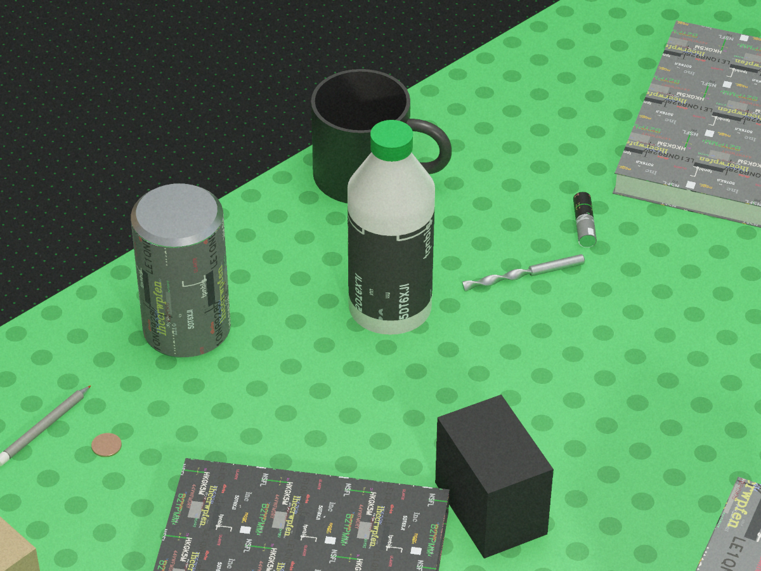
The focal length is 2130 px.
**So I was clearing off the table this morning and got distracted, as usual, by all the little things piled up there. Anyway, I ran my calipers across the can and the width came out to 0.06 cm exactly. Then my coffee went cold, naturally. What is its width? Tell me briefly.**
About 0.06 m, going by the photo. Is 0.06 cm a typo?

